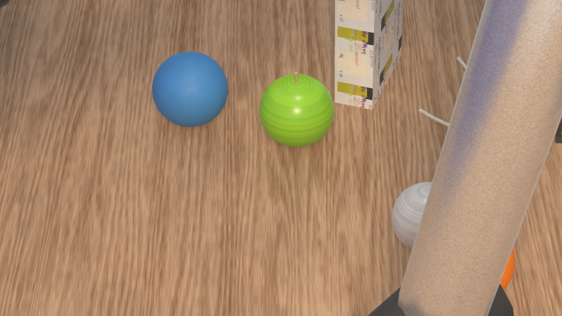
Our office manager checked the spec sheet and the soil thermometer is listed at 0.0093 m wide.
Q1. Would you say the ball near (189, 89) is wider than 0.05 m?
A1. Yes

